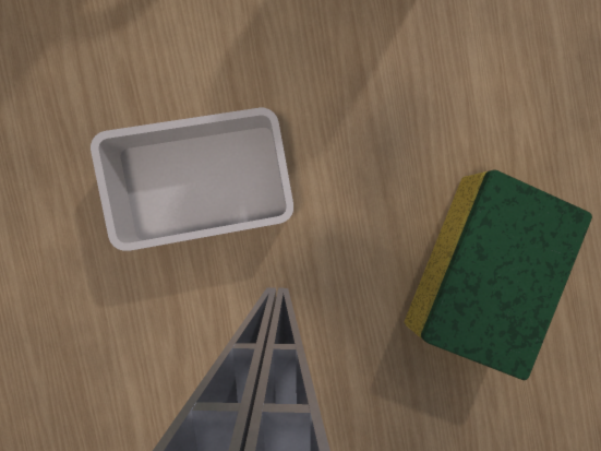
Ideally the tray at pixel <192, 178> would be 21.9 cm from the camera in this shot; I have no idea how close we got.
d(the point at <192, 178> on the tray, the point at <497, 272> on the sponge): 17.4 cm
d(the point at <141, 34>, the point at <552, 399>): 33.5 cm
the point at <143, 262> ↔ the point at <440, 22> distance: 22.7 cm
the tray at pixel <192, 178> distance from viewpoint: 18.4 cm
